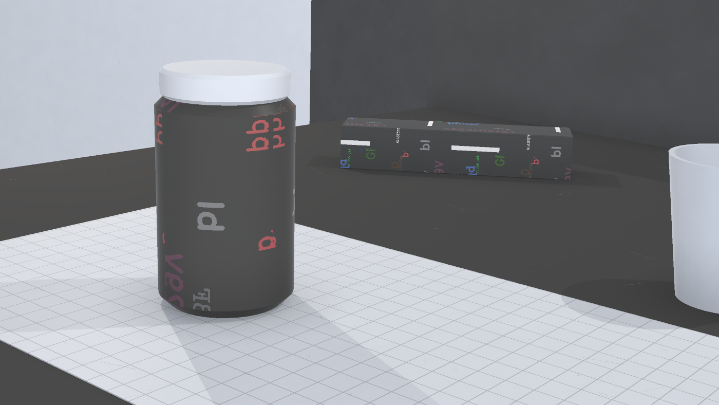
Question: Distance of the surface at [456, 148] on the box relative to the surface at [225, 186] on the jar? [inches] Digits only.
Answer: 15.6

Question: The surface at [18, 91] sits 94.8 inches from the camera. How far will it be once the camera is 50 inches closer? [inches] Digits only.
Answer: 44.8

